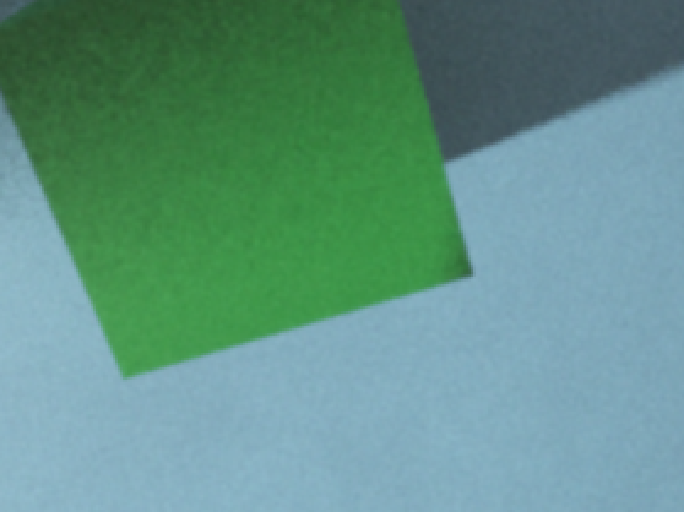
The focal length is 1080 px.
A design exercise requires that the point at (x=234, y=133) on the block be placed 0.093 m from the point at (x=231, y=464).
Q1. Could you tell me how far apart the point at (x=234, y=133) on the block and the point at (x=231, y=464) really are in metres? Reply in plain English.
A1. I get 0.09 m.

